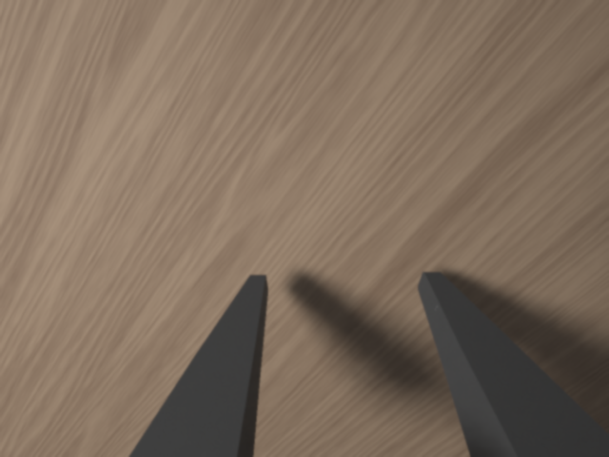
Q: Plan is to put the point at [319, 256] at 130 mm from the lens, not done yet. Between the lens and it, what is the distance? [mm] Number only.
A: 149
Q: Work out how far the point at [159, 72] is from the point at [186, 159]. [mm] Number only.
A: 40
